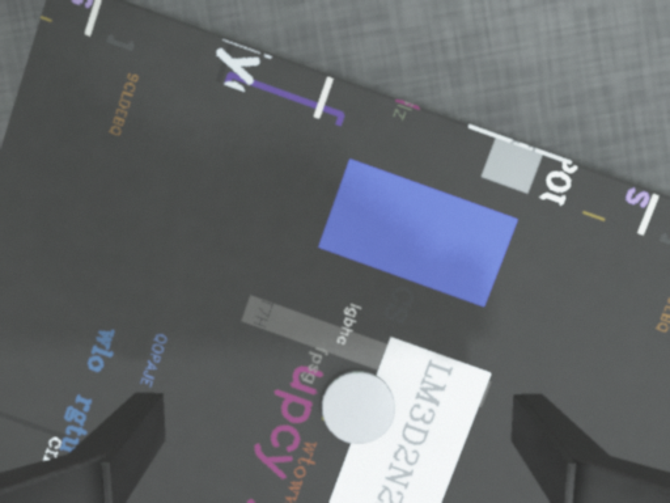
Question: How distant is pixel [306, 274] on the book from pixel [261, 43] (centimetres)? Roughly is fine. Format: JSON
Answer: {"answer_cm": 7}

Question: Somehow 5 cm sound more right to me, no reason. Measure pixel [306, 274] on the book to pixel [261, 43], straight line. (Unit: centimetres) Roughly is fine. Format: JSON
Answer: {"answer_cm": 7}

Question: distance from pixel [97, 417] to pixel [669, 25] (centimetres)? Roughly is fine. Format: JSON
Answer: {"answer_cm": 19}

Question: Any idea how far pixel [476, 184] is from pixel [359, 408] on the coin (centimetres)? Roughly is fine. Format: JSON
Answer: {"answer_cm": 6}

